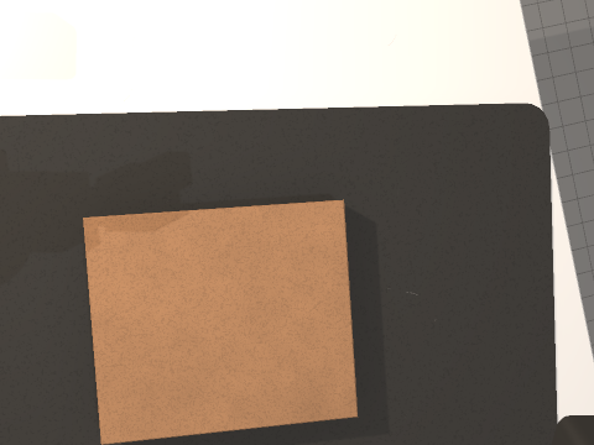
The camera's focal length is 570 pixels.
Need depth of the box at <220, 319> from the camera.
About 34.7 cm
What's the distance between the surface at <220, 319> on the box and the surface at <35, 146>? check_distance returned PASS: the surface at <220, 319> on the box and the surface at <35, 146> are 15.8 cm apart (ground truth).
15.8 cm
